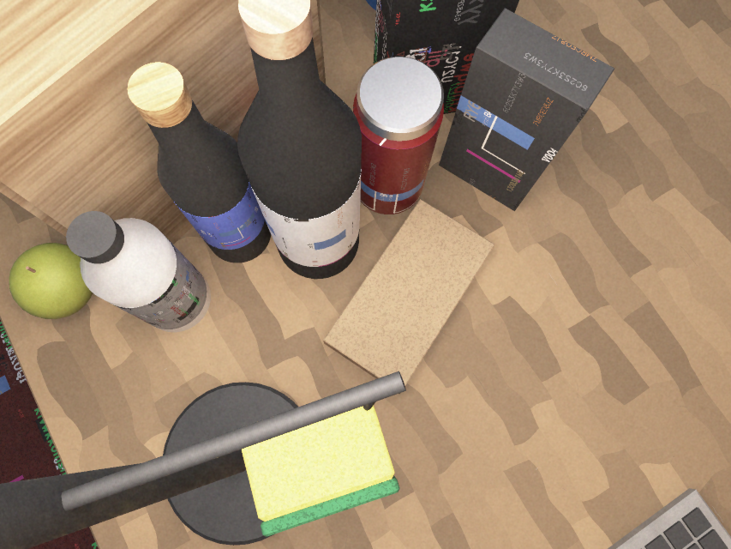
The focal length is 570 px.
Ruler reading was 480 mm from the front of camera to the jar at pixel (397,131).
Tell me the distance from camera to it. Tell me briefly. The camera is 480 mm from the jar at pixel (397,131).
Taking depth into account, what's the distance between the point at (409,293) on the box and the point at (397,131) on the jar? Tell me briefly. It comes to 192 mm.
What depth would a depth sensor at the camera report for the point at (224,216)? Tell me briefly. The camera is 510 mm from the point at (224,216).
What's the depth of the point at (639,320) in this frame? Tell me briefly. It's 632 mm away.
